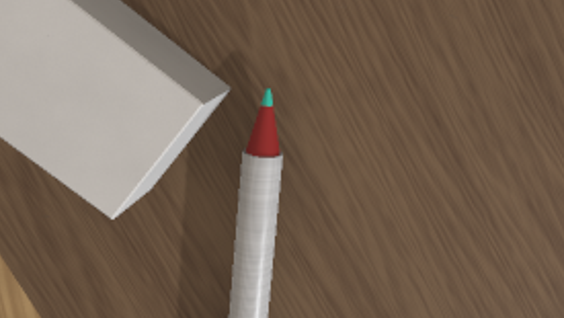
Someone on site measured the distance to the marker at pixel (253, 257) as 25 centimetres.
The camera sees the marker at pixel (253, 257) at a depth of 25 centimetres.
